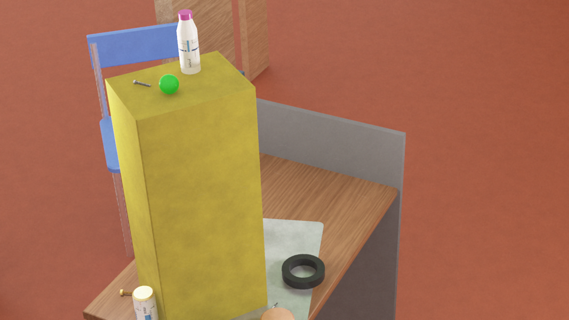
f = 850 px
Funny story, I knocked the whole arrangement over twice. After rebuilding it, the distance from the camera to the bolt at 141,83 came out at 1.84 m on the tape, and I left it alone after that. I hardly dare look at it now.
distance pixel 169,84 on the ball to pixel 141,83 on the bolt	0.09 m.
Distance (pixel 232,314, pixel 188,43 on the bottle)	0.7 m.
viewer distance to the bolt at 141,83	1.84 m.
